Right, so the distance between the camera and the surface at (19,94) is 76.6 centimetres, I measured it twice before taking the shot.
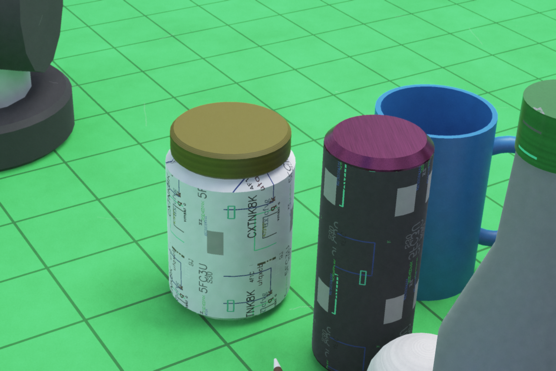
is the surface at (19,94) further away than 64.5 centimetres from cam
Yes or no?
Yes

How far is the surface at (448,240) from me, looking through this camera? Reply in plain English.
60.4 centimetres from the camera.

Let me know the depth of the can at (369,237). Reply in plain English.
The depth is 50.7 centimetres.

